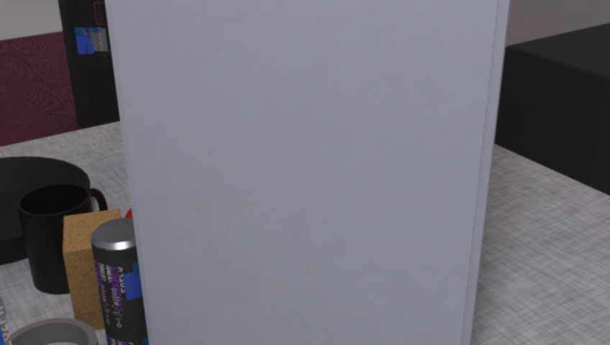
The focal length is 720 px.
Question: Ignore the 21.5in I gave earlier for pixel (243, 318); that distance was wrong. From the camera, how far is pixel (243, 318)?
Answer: 23.8in

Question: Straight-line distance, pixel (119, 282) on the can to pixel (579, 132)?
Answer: 42.7in

